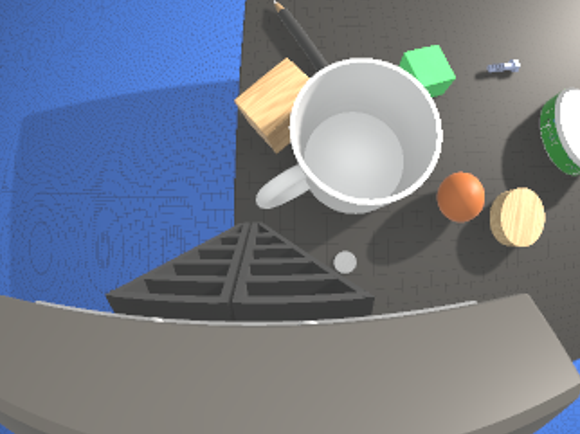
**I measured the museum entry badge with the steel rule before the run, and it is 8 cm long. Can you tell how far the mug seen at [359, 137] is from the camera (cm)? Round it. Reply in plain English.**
The camera is separated from the mug seen at [359, 137] by 25 cm.

